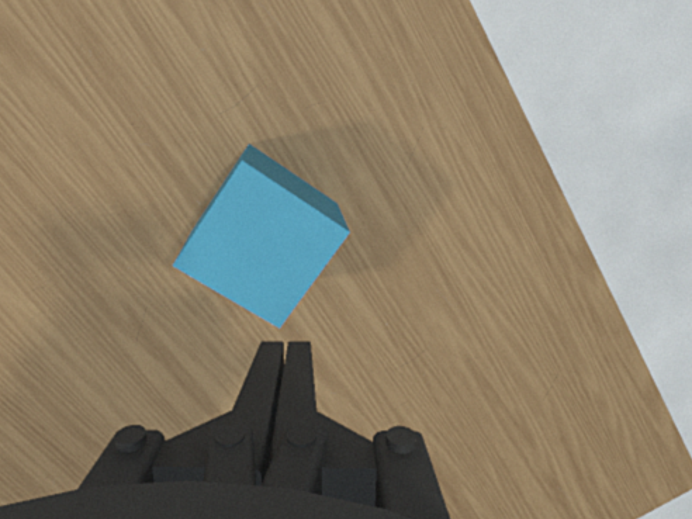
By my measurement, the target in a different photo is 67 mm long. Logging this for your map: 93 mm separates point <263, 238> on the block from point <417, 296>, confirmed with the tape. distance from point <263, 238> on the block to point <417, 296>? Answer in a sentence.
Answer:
It's 93 mm, as stated.
